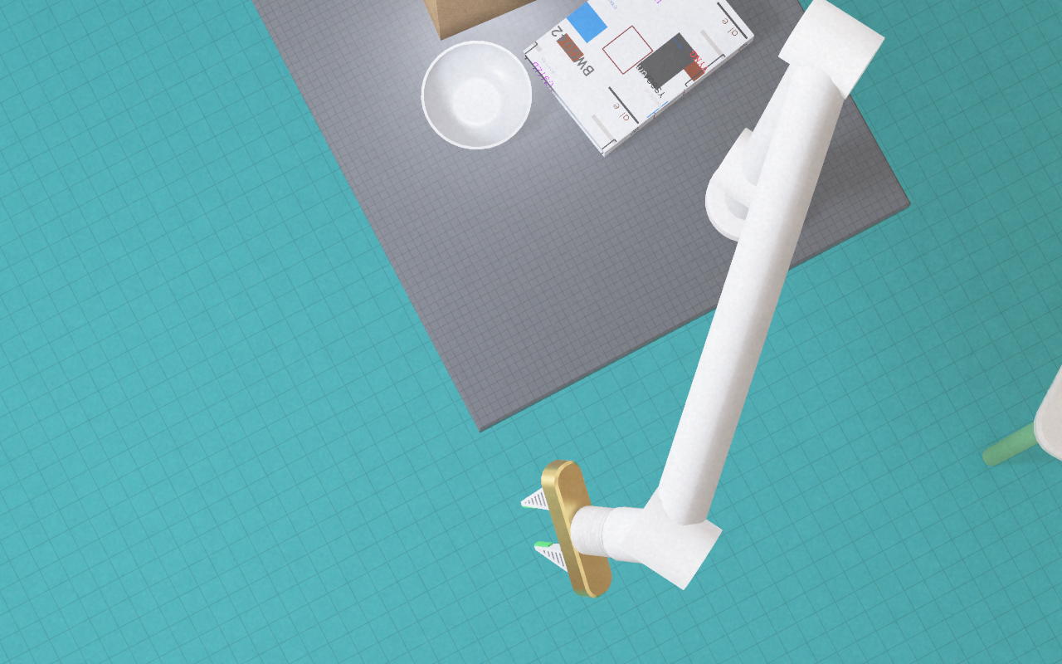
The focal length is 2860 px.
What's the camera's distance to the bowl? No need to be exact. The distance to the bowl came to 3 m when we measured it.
The camera is 3 m from the bowl.

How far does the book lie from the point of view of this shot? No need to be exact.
The camera is 3 m from the book.

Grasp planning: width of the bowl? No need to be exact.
0.1 m wide.

